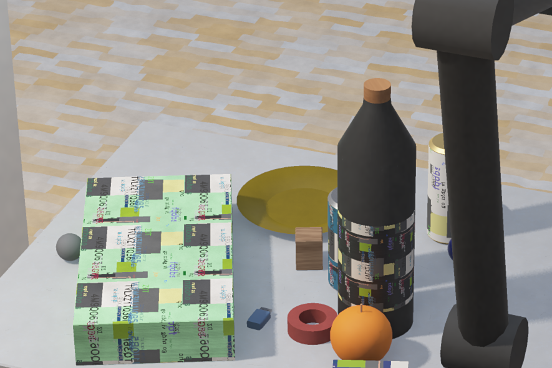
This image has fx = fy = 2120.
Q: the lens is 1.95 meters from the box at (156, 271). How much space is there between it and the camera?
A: 1.95 meters
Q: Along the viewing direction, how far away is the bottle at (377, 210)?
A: Approx. 1.85 meters
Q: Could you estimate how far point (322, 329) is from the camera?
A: Approx. 1.92 meters
